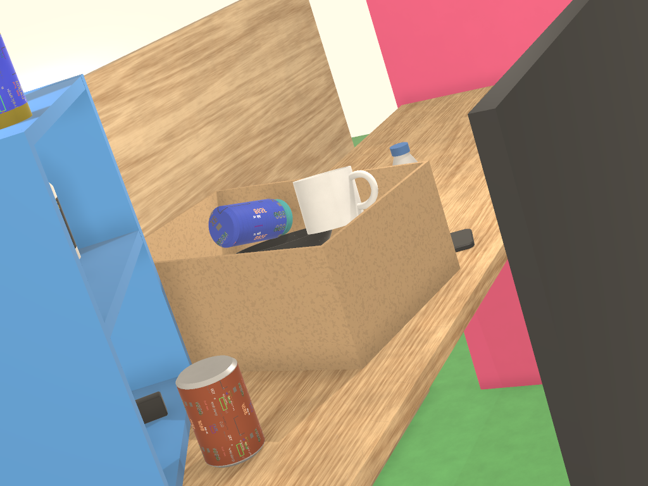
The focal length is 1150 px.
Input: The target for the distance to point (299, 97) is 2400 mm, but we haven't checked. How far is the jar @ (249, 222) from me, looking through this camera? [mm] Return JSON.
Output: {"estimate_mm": 1681}
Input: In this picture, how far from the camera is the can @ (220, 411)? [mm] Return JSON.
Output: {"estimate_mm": 1289}
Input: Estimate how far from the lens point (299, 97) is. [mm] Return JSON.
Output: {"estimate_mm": 2784}
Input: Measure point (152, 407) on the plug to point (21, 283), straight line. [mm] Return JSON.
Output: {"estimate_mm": 357}
